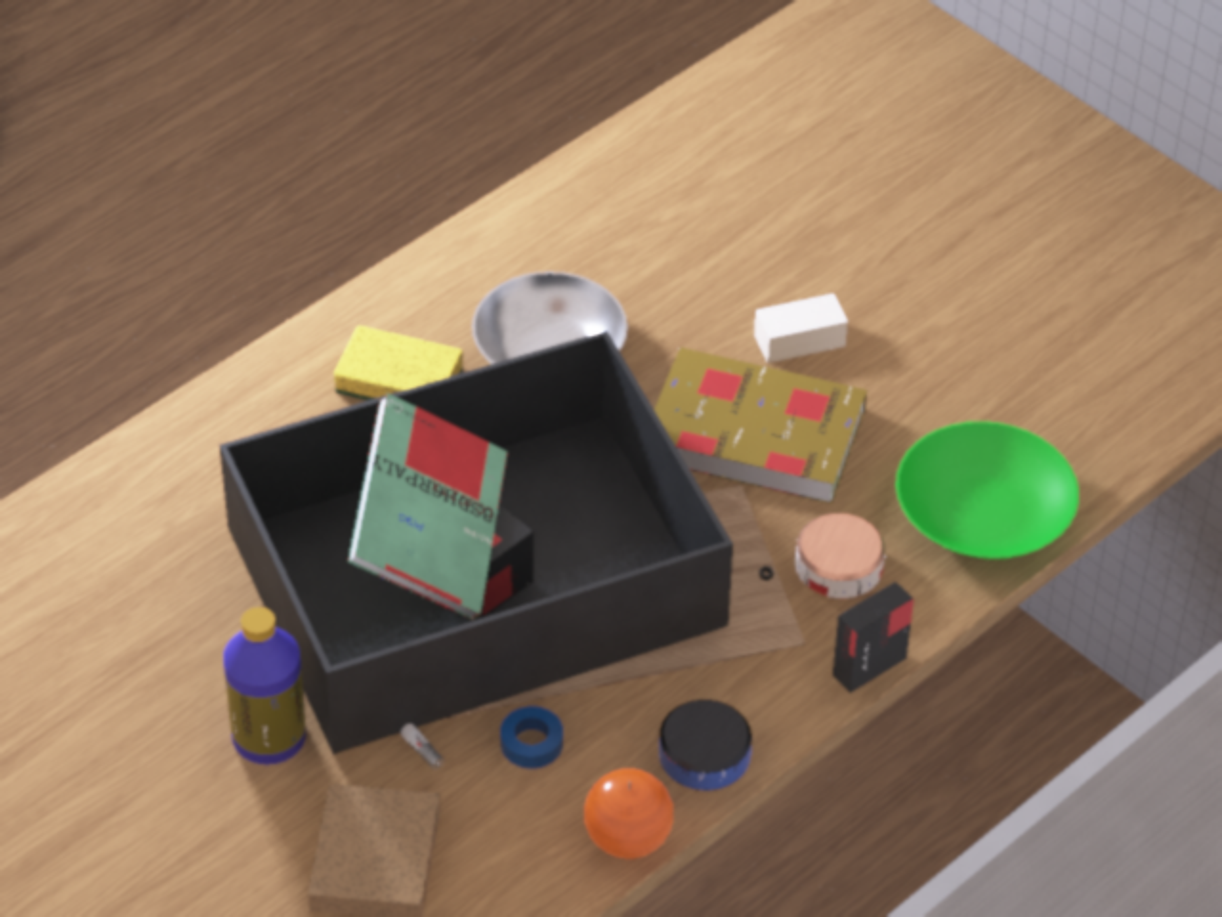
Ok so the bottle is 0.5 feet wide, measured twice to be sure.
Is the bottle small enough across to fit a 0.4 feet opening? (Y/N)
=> N
